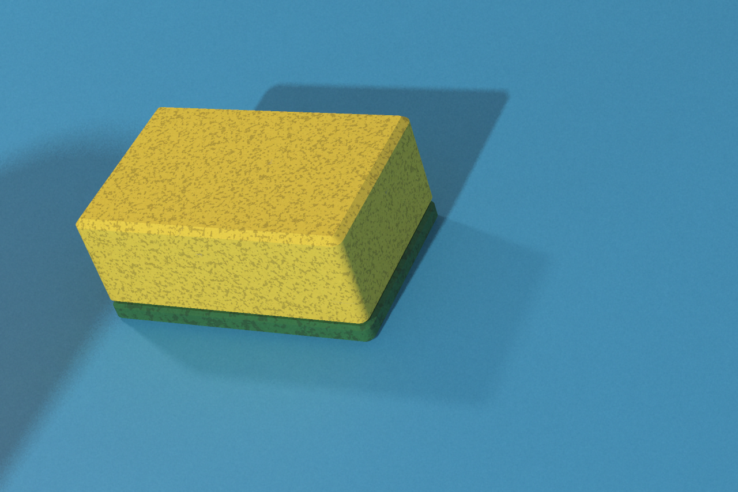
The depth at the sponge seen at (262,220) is 48.3 cm.
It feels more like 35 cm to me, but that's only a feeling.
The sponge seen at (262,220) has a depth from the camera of 48.3 cm.
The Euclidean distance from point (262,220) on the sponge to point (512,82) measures 12.2 cm.
